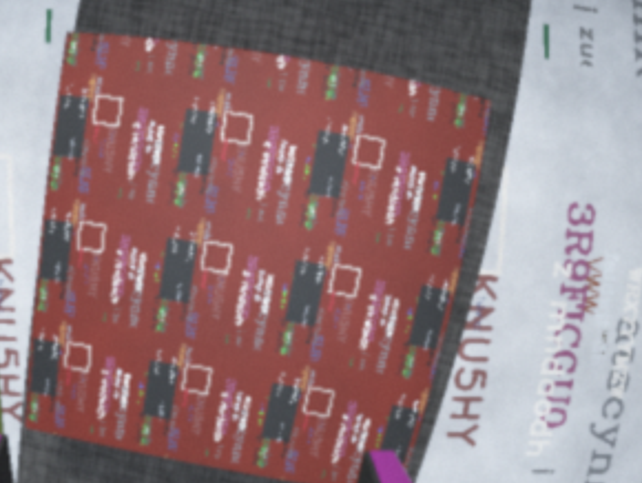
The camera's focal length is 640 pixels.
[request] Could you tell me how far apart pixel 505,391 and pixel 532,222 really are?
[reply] 5 inches
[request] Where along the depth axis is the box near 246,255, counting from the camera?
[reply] 14.8 inches
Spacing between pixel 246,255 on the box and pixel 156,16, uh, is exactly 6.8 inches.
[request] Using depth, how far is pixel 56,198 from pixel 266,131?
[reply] 4.7 inches
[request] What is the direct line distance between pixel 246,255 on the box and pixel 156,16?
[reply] 6.8 inches
